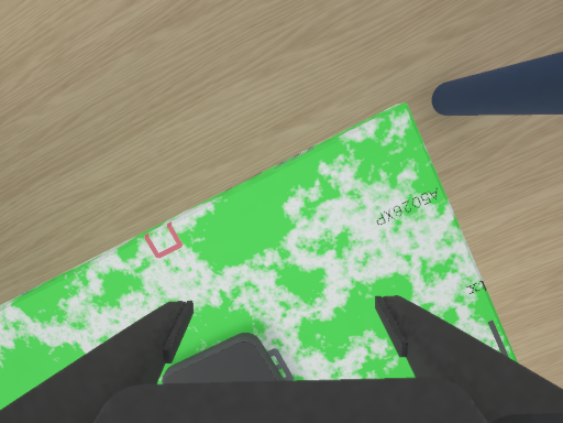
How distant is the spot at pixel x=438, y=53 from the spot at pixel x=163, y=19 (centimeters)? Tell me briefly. Approximately 75.1 cm.
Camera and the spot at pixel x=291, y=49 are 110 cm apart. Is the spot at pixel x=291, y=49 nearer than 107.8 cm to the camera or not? No.
